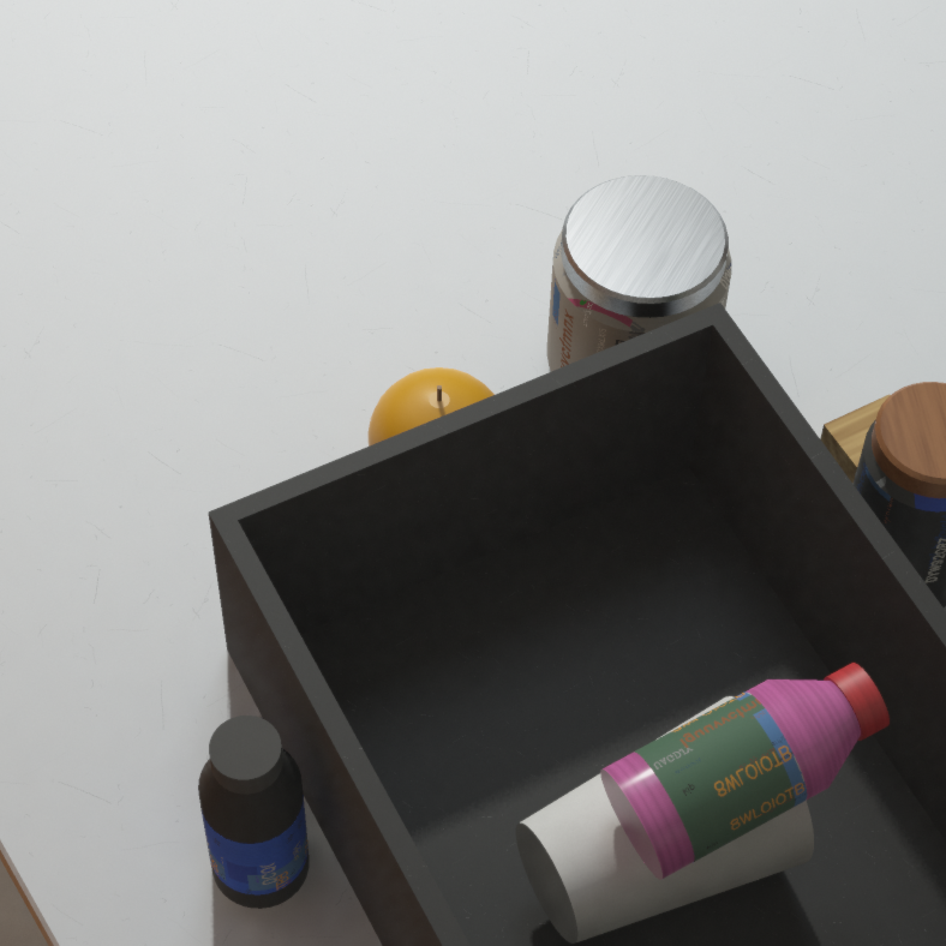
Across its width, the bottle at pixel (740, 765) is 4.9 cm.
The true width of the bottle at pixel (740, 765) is 4.9 cm.
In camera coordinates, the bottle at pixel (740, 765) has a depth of 94.6 cm.
